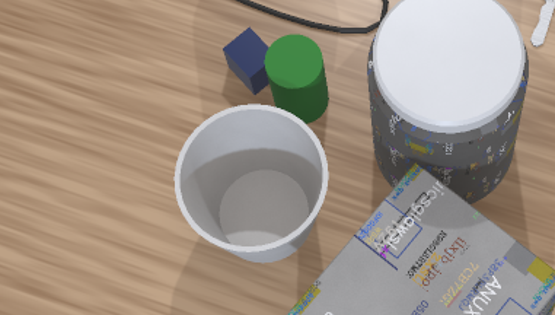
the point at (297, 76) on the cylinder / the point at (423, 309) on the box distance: 16.3 cm
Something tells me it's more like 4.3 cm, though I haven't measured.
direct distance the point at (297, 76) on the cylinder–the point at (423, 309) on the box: 16.3 cm
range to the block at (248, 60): 89.7 cm
